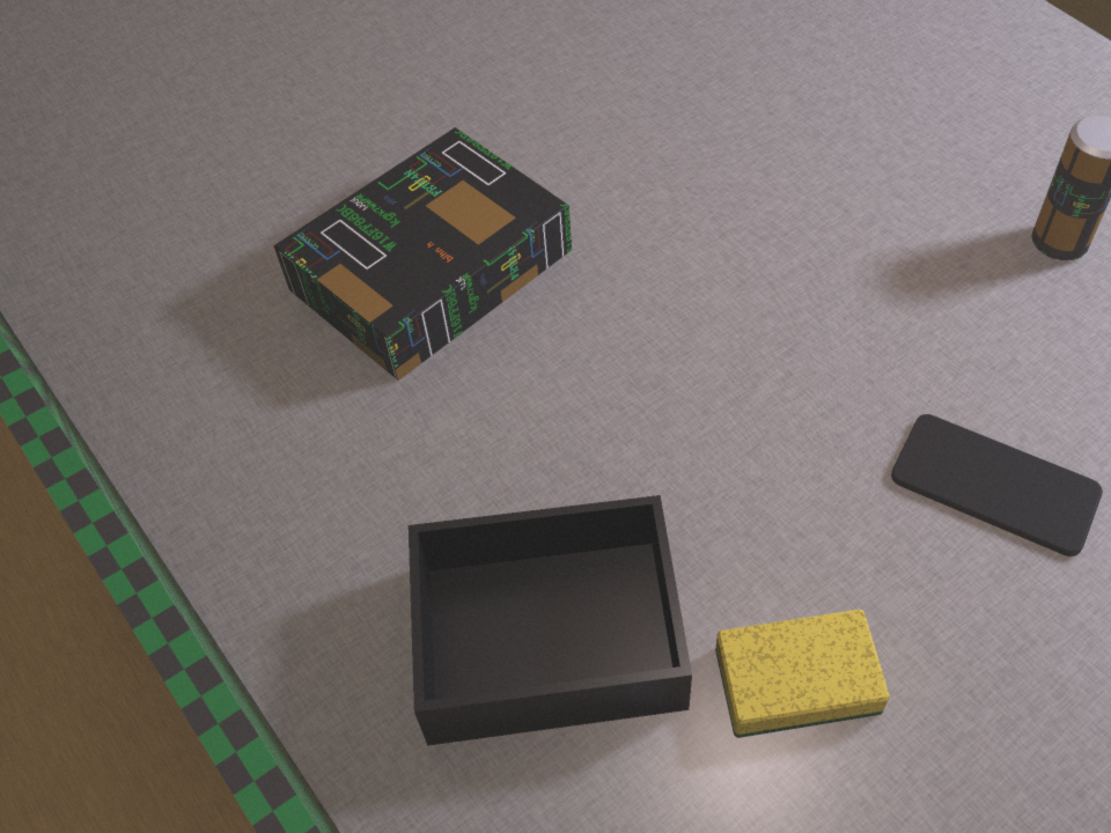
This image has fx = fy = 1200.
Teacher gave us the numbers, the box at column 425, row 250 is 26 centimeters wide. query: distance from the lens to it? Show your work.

Physical size = 26.0 cm (your figure)
Edges: (326, 320), (522, 173)
Size in the image = √((522 − 326)² + (320 − 173)²) = 245 px
Depth = focal length × physical size ÷ size in the image = 1200 × 26.0 ÷ 245 = 127.3 cm
